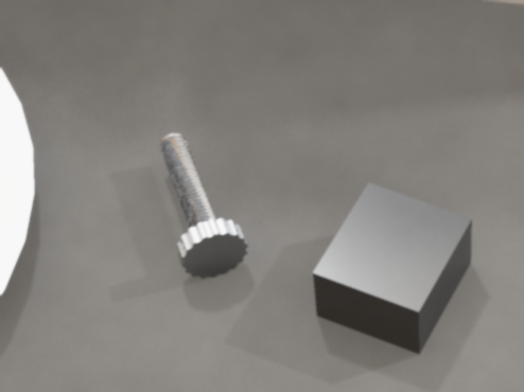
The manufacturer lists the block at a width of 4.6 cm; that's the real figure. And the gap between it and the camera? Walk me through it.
Actual span: about 4.6 cm, as given
Edge pixels: (331, 243), (454, 289)
Span in pixels = sqrt((454 - 331)^2 + (289 - 243)^2) = 131 px
Focal length: about 1990 px
Distance from the camera = focal length * actual span / span in pixels = 1990 * 4.6 / 131 = 69.9 cm
